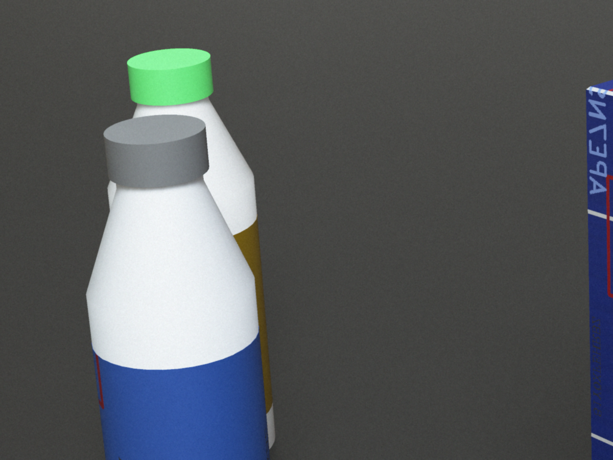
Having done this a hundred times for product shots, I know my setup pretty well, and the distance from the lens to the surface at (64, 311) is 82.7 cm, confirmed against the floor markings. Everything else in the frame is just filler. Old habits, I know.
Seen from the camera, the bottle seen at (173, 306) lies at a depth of 51.4 cm.
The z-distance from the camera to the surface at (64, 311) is 82.7 cm.
